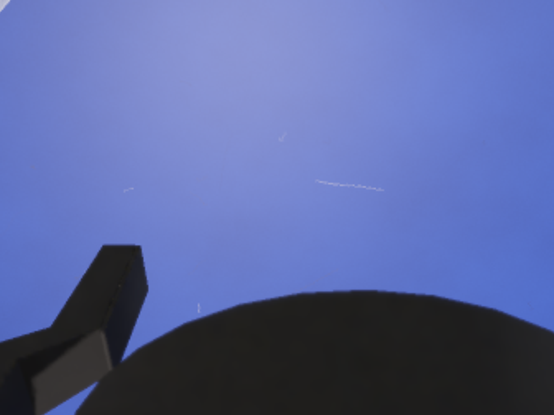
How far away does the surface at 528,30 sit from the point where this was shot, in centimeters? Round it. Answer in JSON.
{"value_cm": 22}
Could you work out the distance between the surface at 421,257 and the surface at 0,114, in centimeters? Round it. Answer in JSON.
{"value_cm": 15}
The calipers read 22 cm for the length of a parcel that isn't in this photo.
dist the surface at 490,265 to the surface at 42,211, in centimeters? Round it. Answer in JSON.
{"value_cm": 17}
